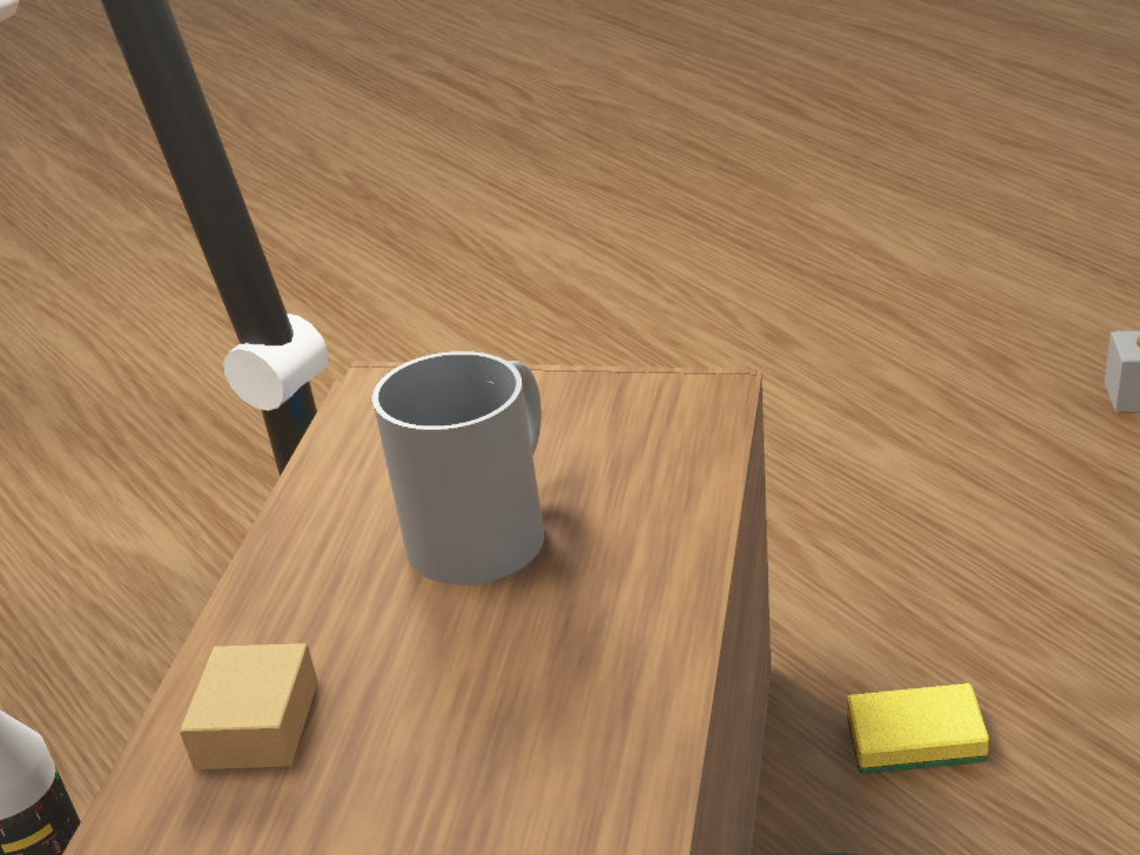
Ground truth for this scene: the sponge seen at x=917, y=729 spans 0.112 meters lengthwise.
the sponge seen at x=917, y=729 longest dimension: 0.112 meters
